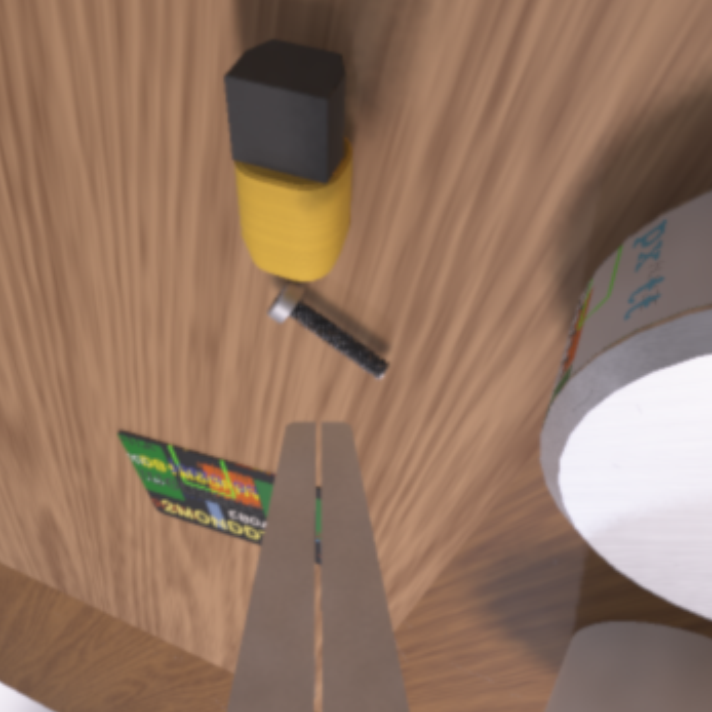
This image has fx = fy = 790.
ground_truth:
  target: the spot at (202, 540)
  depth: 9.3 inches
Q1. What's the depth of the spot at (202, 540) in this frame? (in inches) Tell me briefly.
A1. 9.3 inches.

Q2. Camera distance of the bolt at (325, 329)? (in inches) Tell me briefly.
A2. 5.3 inches.

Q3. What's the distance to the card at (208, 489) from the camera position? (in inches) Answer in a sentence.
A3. The camera is 8.1 inches from the card at (208, 489).

